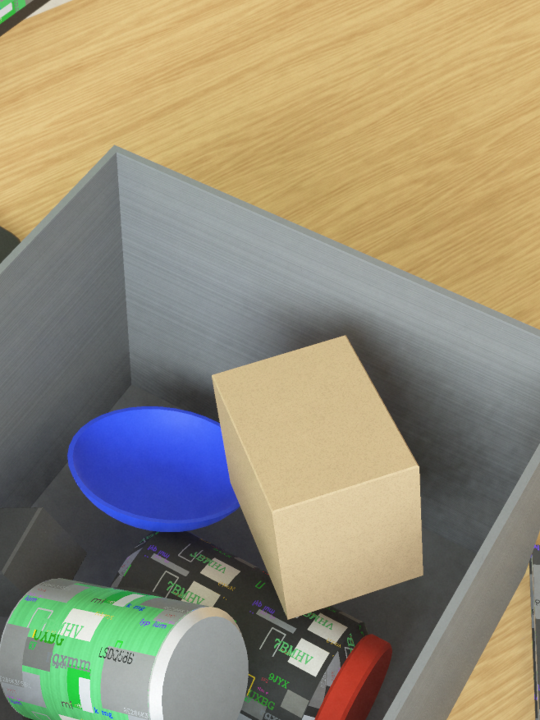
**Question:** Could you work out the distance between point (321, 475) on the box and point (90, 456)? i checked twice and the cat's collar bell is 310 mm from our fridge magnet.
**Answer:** Looks like 196 mm.

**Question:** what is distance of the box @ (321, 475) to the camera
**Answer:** 708 mm from the camera.

